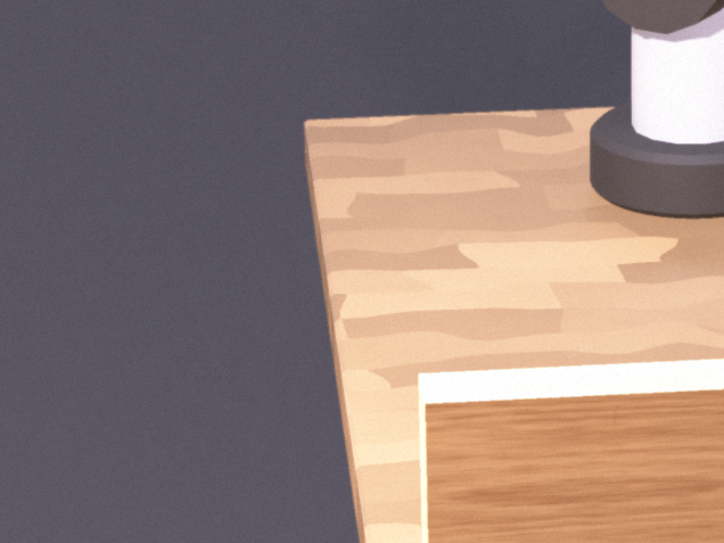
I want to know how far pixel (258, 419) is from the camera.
Depth: 3.36 m.
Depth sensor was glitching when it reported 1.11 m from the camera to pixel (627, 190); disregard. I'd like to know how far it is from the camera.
1.92 m.
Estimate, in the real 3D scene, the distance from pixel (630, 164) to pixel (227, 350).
Estimated: 1.64 m.
